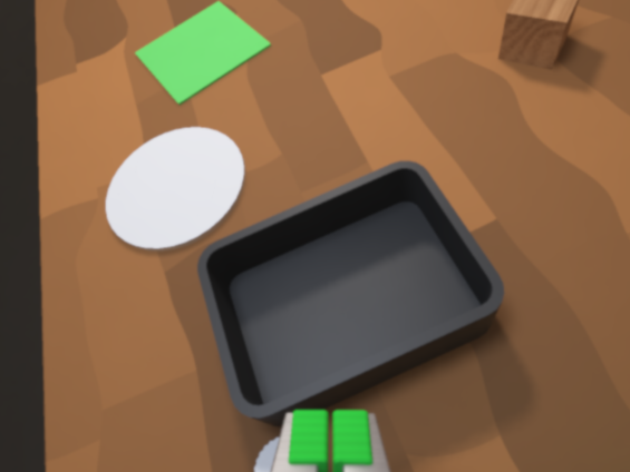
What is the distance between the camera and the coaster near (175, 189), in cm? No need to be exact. around 29 cm
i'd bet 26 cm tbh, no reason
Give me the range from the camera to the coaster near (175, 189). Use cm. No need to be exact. around 29 cm
